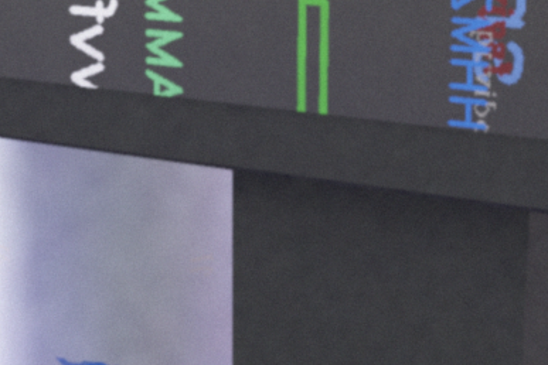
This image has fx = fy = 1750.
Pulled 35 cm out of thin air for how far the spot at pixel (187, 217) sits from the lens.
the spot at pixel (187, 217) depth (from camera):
43.4 cm.
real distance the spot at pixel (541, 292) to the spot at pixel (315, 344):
4.1 cm.
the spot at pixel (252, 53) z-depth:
29.1 cm.
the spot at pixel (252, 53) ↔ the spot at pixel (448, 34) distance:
3.5 cm.
